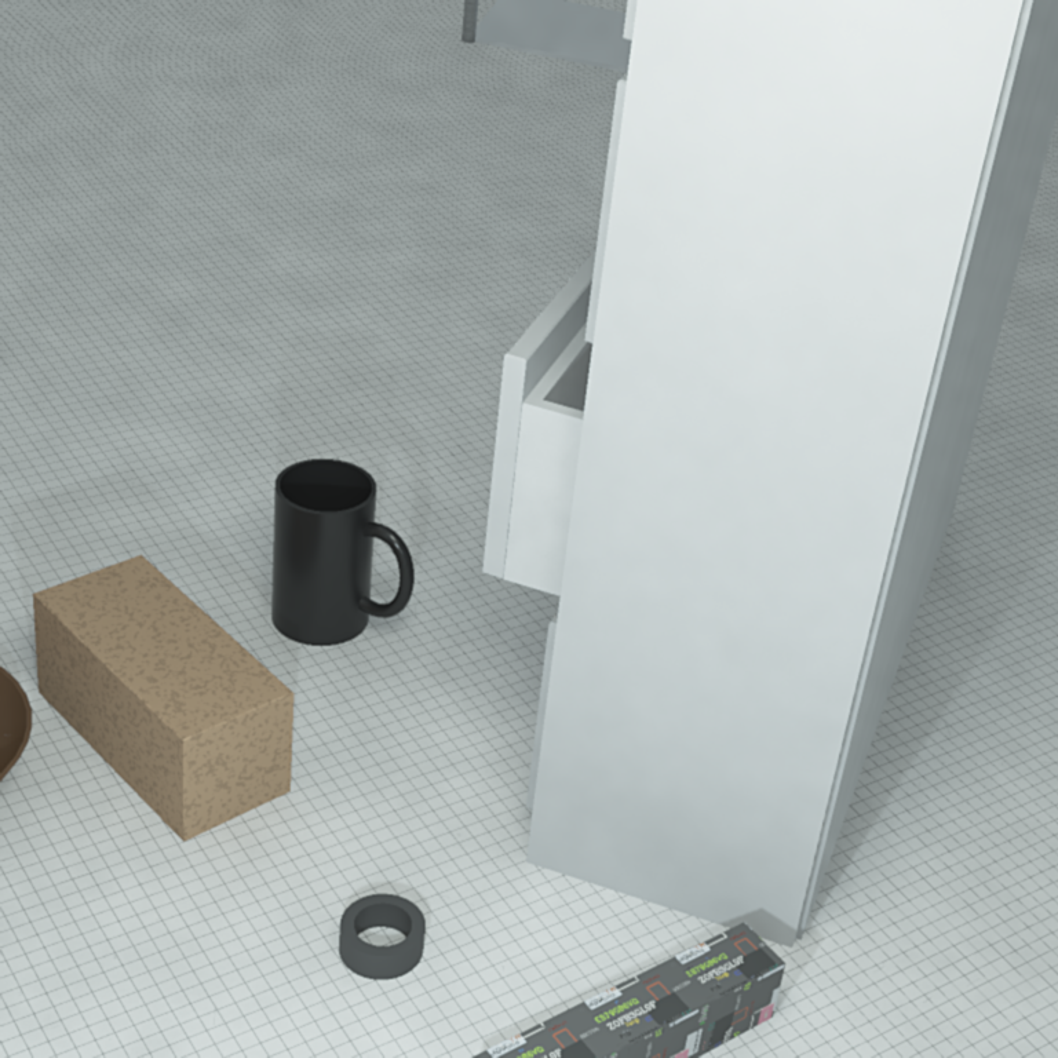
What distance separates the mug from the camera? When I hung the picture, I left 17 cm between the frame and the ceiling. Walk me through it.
Real size ≈ 9.0 cm
Opposite edges: (273, 552), (409, 552)
Size in pixels = 409 - 273 = 136 px
Focal length ≈ 1950 px
Depth = focal length * real size / size in pixels = 1950 * 9.0 / 136 = 129.0 cm
